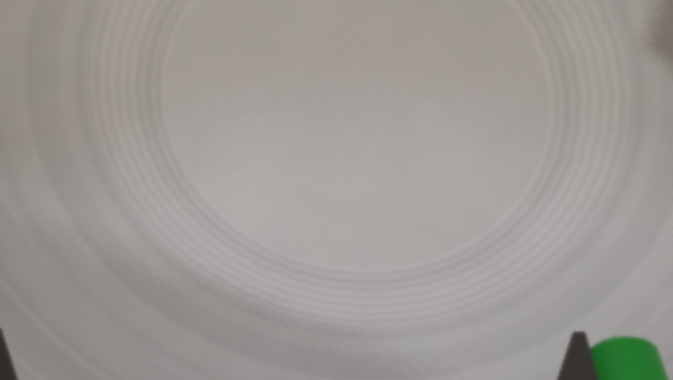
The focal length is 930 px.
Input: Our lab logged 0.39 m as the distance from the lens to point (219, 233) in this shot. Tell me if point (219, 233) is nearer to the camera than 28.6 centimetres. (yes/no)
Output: No
